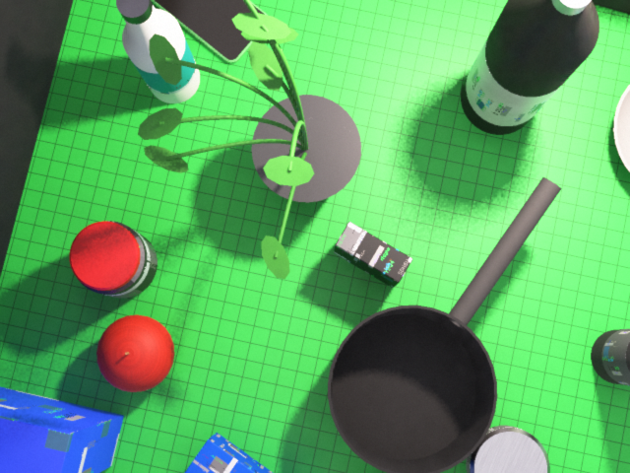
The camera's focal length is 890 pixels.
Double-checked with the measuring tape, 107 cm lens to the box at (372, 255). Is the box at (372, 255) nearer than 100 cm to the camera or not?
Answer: No
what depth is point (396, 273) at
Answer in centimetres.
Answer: 106.7 cm
